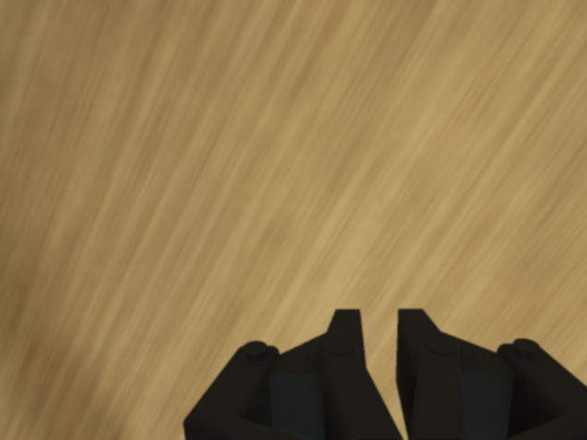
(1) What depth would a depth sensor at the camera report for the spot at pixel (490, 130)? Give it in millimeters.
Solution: 280 millimetres
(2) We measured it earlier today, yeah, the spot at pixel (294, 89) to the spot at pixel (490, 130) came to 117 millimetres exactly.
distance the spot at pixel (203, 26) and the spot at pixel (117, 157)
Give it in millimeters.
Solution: 95 millimetres
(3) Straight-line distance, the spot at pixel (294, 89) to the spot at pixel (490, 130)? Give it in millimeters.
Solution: 117 millimetres
